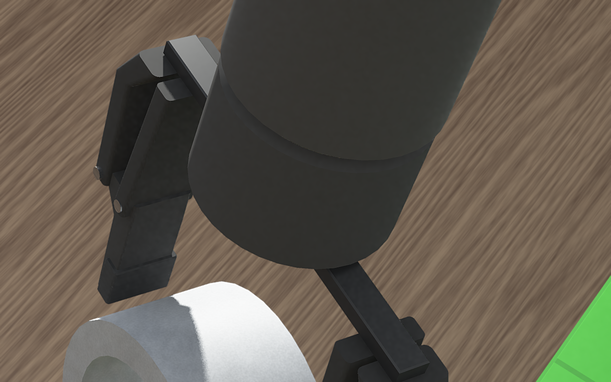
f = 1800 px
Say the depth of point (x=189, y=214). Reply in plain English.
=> 170.4cm.
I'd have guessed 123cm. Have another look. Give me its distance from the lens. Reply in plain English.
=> 170.4cm, roughly.
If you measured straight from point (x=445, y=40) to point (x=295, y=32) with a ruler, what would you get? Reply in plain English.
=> roughly 3.7cm
